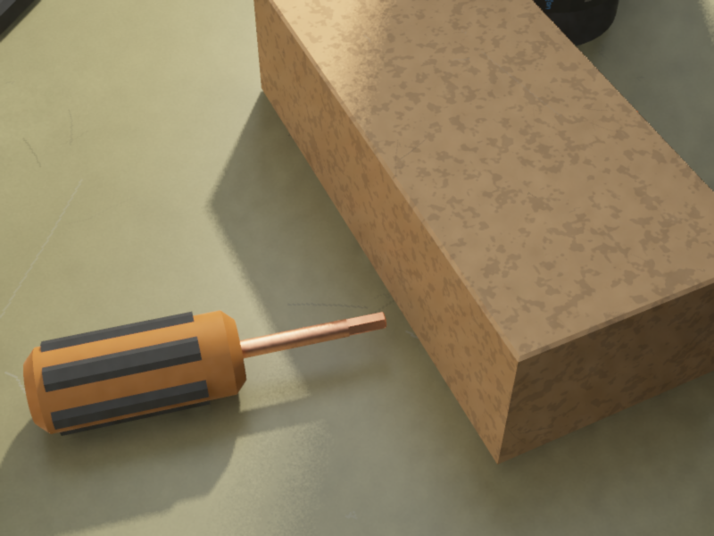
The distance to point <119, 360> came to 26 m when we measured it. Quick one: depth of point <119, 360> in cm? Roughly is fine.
It looks closer to 26 cm, so I'd double-check that 26 m.
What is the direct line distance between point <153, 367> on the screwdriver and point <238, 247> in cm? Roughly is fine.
6 cm
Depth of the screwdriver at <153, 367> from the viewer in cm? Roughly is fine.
26 cm
